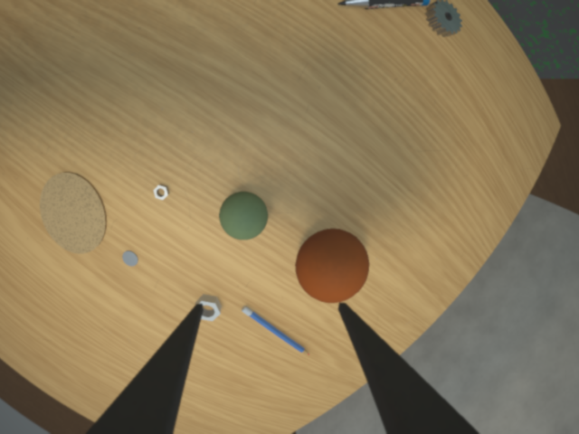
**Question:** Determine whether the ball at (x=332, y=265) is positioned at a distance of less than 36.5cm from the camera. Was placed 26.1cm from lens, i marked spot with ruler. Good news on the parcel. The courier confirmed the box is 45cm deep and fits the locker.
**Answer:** Yes.

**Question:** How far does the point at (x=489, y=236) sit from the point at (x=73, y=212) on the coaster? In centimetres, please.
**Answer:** About 60.6cm.

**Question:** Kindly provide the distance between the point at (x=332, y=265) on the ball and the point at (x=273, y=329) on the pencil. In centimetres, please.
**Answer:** About 16cm.

